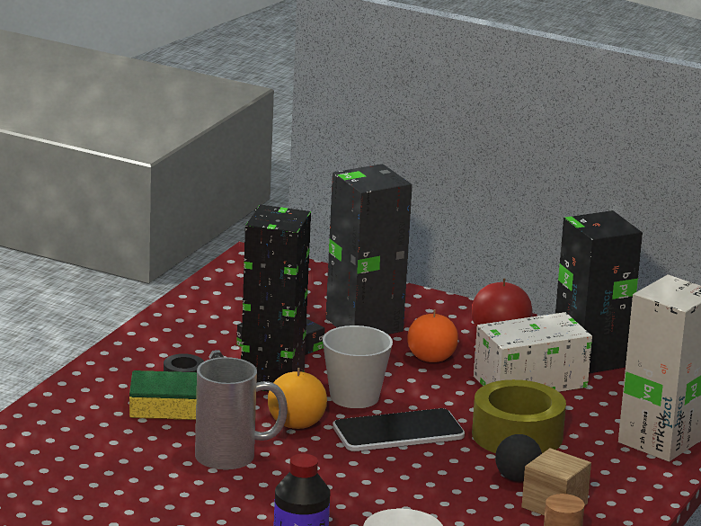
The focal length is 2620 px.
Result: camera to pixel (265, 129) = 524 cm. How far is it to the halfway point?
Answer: 262 cm
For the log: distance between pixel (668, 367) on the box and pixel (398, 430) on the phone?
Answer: 33 cm
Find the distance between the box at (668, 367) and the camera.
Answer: 305 cm
